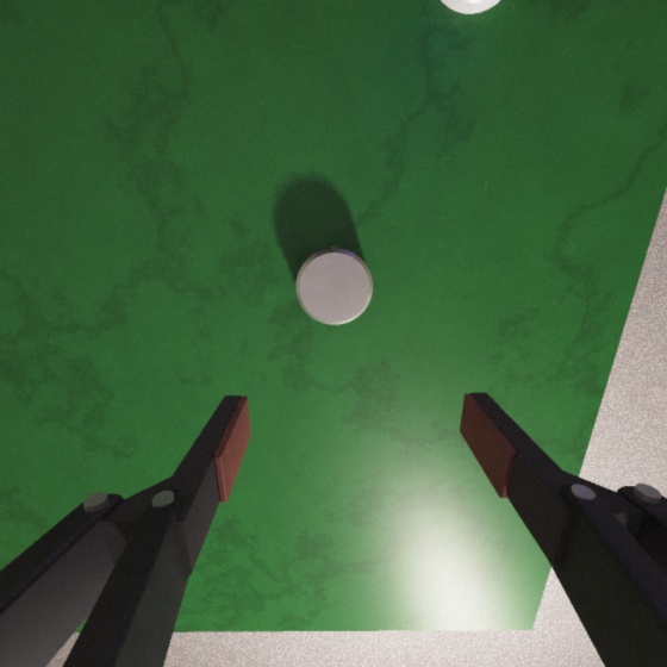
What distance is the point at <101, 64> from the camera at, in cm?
34
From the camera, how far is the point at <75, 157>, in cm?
36
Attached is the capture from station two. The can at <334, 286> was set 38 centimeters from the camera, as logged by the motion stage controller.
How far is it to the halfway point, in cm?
19
